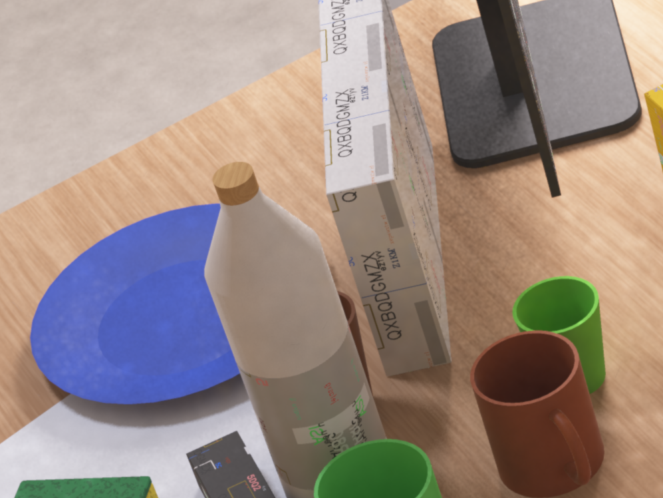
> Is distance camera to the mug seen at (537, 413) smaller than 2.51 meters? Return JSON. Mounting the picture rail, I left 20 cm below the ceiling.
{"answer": true}
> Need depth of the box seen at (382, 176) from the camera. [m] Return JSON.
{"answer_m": 2.28}
